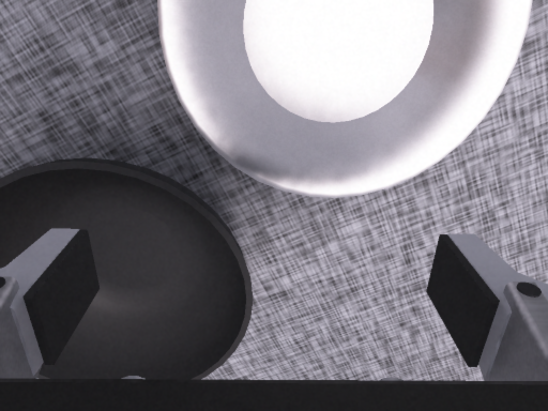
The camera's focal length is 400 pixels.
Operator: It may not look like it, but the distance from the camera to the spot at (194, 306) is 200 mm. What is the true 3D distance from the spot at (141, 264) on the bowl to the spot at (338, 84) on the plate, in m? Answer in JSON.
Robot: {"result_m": 0.124}
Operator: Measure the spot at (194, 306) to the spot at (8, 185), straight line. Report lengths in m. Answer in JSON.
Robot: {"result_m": 0.098}
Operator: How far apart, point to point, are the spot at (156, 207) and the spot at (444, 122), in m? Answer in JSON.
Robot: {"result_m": 0.127}
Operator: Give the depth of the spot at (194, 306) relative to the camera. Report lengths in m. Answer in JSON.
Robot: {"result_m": 0.2}
